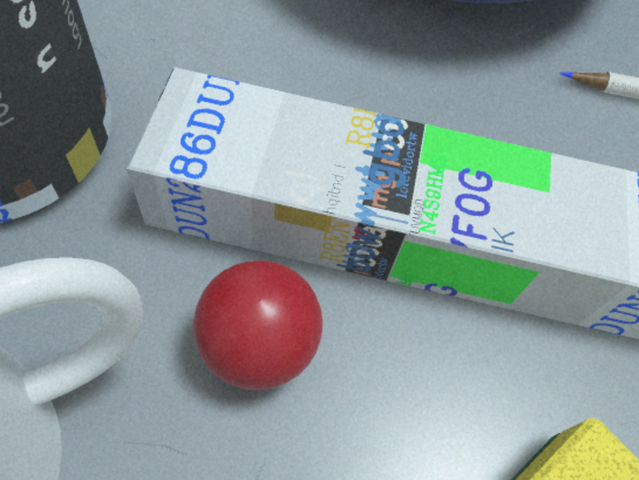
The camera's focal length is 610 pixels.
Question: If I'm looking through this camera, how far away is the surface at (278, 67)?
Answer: ~10.6 inches

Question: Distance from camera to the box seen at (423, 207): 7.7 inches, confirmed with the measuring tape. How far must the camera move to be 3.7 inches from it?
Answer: 4 inches

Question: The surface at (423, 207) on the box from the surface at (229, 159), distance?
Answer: ~2.5 inches

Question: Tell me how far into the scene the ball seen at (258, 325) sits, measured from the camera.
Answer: ~6.7 inches

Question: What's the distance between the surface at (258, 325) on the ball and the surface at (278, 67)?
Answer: ~5.5 inches

